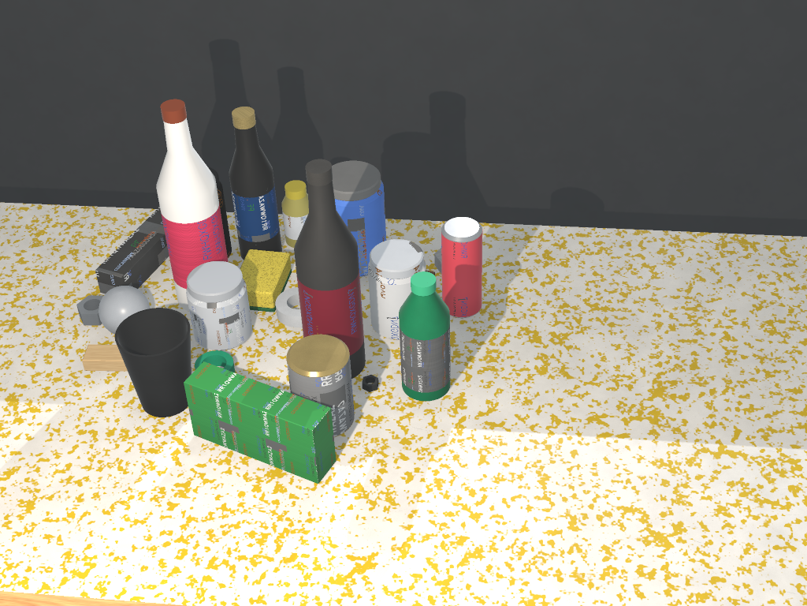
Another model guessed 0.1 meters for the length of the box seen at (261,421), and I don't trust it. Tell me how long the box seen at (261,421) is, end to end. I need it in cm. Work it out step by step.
Depth ≈ 146.4 cm
Endpoints: (185, 391), (334, 449)
Span in pixels = √((334 − 185)² + (449 − 391)²) = 160 px
Focal length ≈ 1250 px
Actual span = depth × span in pixels / focal length = 146.4 × 160 / 1250 = 18.7 cm
